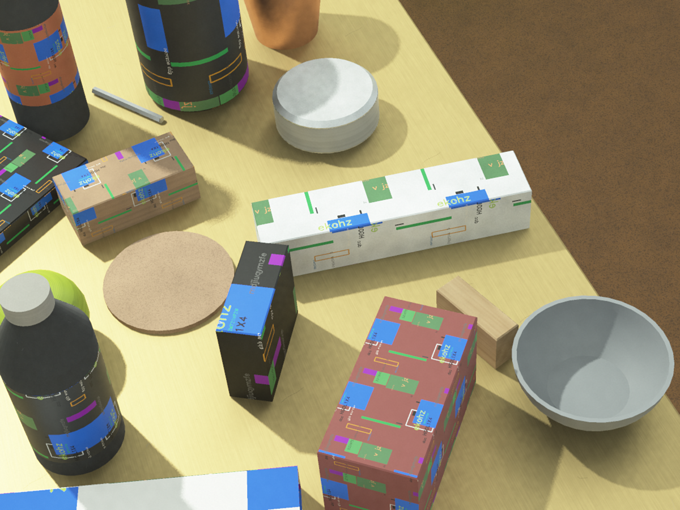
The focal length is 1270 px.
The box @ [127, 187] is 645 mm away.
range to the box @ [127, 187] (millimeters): 645
